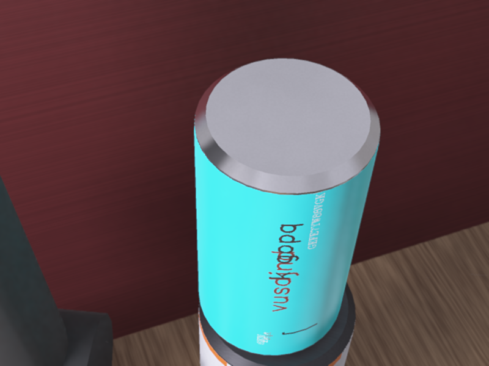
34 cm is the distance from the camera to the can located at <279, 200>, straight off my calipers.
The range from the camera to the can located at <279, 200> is 34 cm.
